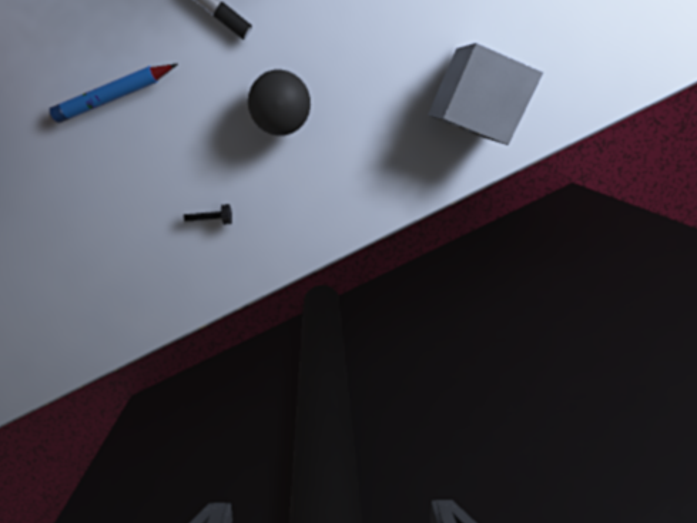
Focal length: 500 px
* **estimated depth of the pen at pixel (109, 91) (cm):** 31.9
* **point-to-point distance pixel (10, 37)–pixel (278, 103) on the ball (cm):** 17.9
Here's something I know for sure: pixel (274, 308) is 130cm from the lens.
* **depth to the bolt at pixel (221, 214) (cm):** 36.7
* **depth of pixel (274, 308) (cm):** 130
